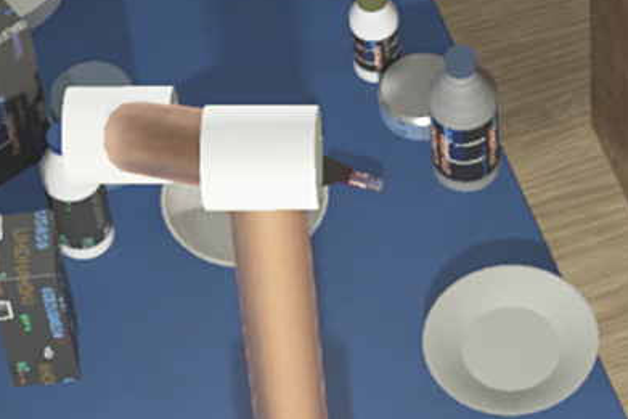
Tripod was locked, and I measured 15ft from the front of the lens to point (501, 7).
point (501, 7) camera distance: 15ft
